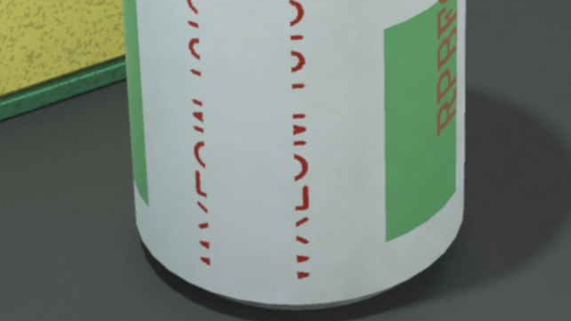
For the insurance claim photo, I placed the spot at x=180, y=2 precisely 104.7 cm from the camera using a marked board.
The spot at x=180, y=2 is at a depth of 104.7 cm.
